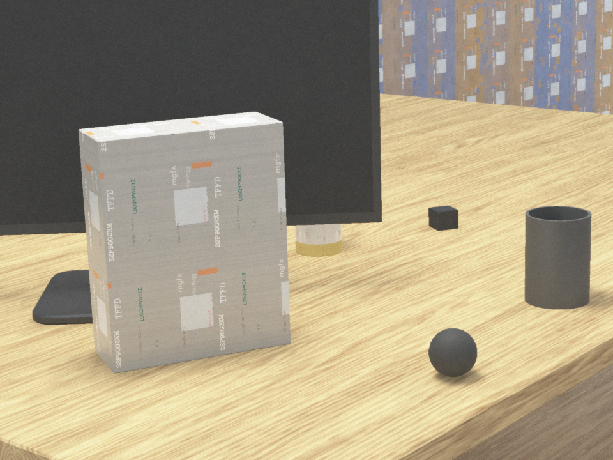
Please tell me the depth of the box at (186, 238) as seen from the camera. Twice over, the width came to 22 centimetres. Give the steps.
Real span = 22.0 cm (as stated)
Edge pixels: (88, 249), (286, 235)
Apparent span = √((286 − 88)² + (249 − 235)²) = 198 px
Focal length ≈ 1340 px
Distance = focal length × real span / apparent span = 1340 × 22.0 / 198 = 148.9 cm
